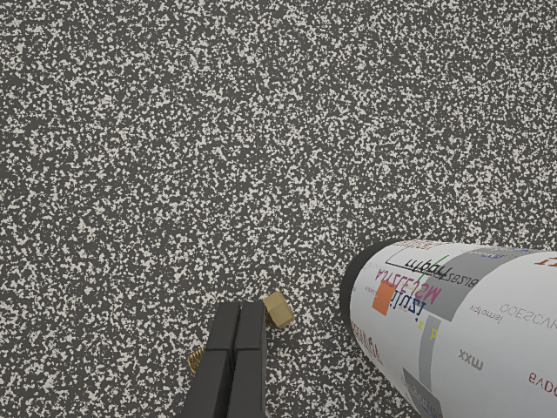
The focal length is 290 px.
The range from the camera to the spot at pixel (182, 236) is 0.127 metres.
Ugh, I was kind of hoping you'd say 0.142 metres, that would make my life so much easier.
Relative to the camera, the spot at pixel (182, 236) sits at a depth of 0.127 metres.
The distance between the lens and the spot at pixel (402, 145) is 0.139 metres.
